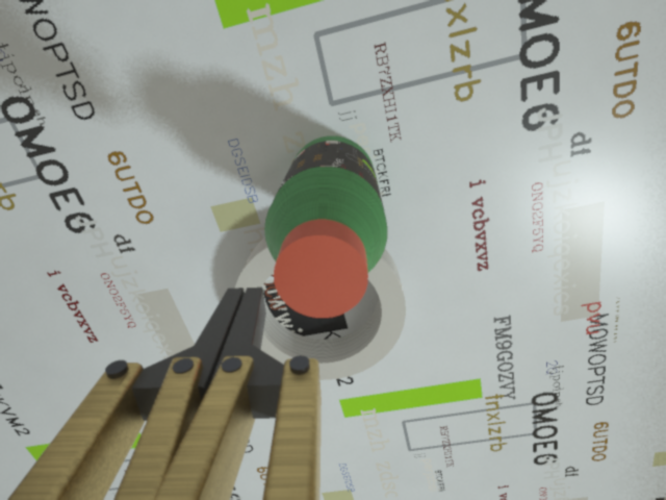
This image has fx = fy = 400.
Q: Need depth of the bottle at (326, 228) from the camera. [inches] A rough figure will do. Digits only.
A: 5
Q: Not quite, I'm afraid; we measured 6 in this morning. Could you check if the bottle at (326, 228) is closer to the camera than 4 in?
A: no
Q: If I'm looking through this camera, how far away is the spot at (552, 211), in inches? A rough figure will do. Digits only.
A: 11
